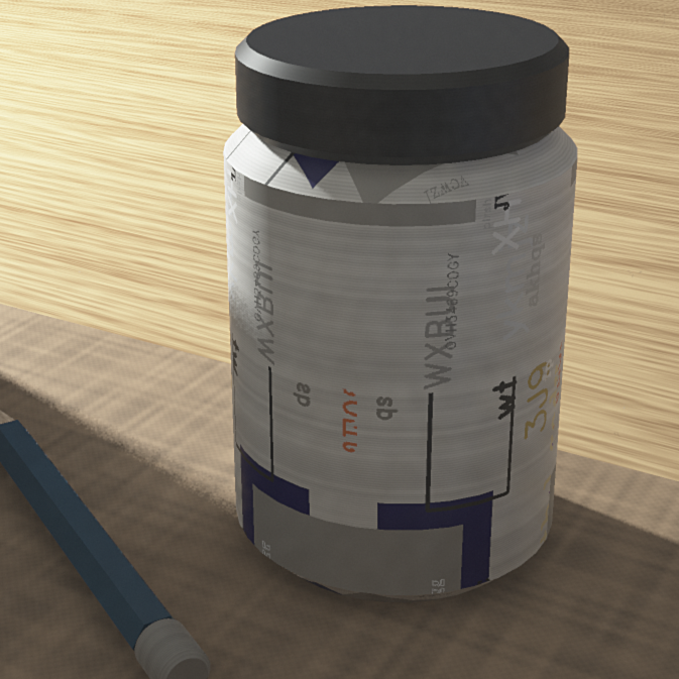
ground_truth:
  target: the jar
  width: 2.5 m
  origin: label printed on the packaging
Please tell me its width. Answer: It looks closer to 0.06 m, so I'd double-check that 2.5 m.
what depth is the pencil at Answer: ~0.25 m
